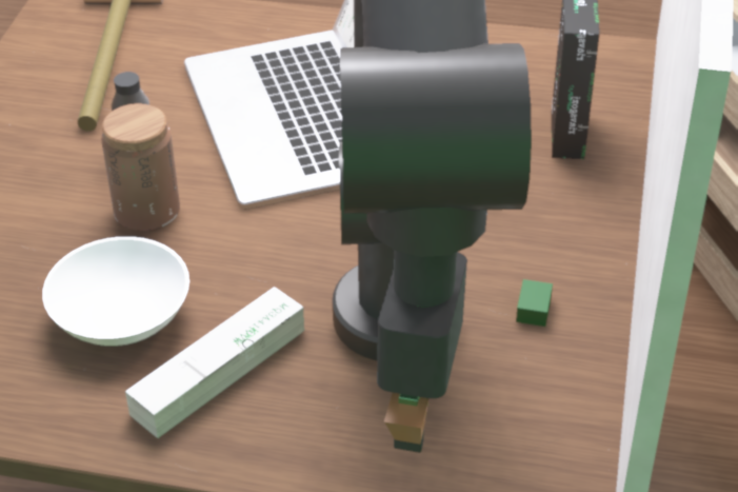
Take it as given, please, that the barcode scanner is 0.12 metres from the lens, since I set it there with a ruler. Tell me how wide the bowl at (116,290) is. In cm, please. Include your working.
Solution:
Distance: about 150.8 cm
Opposite edges: (43, 291), (186, 291)
Apparent size = 186 - 43 = 143 px
Focal length: about 1410 px
Real size = distance * apparent size / focal length = 150.8 * 143 / 1410 = 15.3 cm
